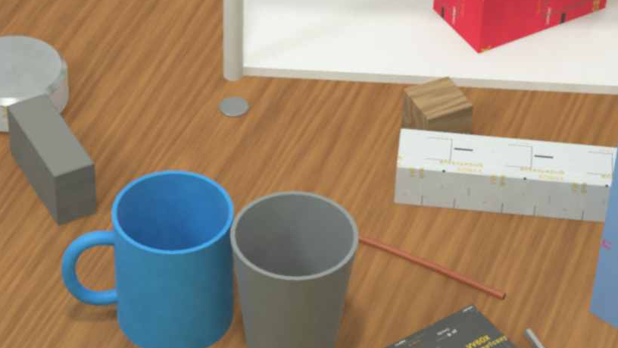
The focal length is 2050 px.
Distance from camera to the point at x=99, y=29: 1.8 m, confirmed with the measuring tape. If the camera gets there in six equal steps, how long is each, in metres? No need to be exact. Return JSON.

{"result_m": 0.3}

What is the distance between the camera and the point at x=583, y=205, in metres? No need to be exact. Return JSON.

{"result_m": 1.6}

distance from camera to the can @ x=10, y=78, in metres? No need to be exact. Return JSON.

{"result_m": 1.7}

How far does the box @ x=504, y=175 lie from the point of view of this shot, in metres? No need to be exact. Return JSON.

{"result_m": 1.6}

